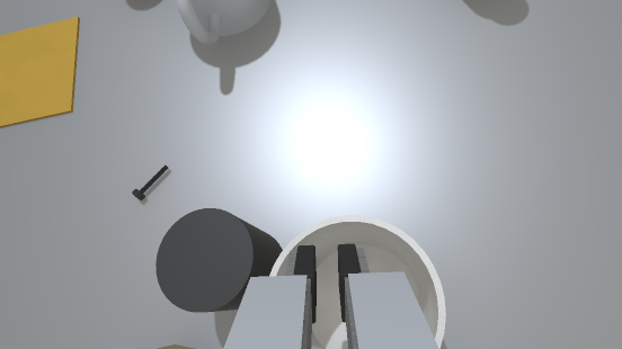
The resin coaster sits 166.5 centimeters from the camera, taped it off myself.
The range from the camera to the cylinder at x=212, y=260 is 20.5 centimeters.
